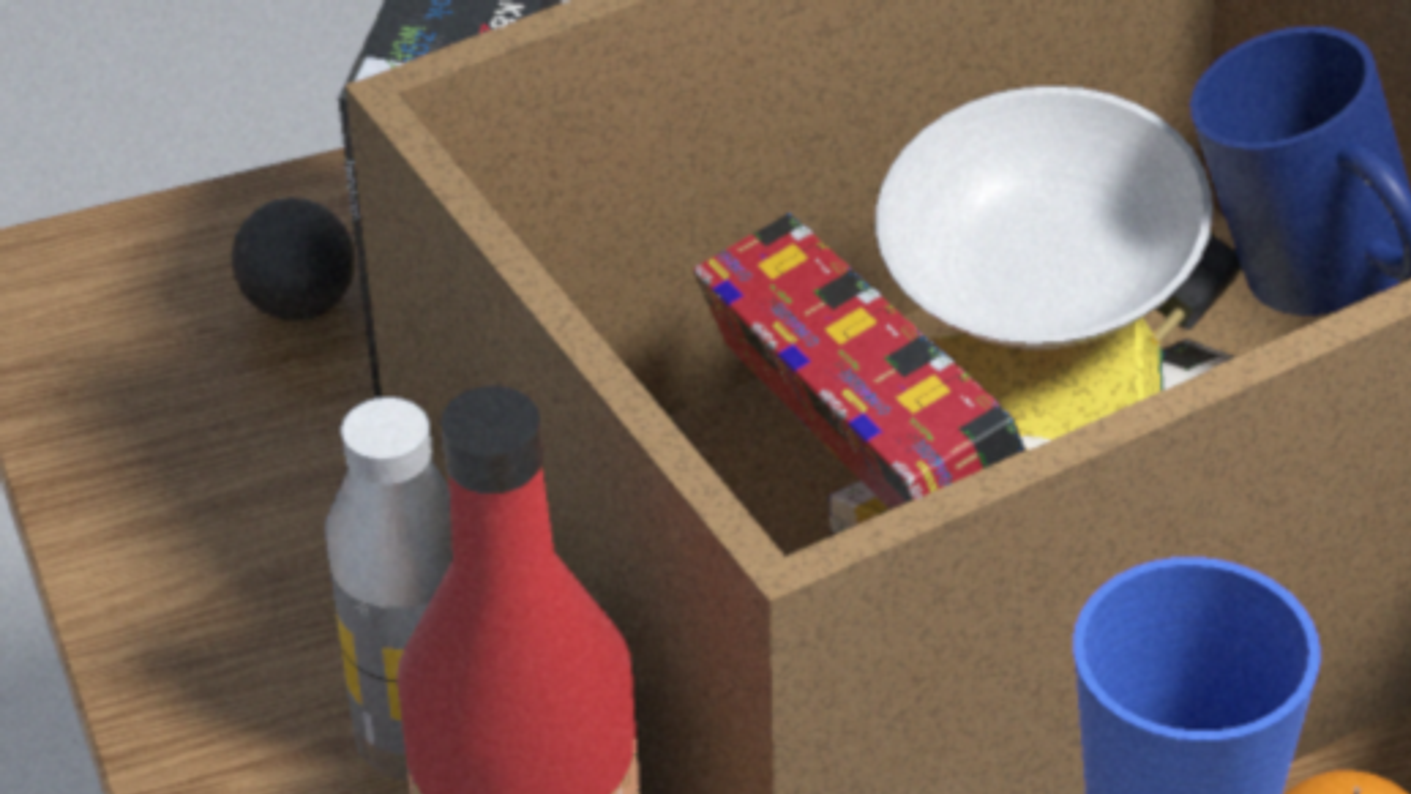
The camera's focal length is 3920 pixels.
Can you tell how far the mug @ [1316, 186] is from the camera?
Approx. 1.41 m
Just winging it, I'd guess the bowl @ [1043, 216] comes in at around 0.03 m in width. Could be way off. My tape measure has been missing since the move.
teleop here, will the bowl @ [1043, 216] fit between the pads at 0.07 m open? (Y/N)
N
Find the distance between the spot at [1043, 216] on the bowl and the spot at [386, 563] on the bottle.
Approx. 0.29 m
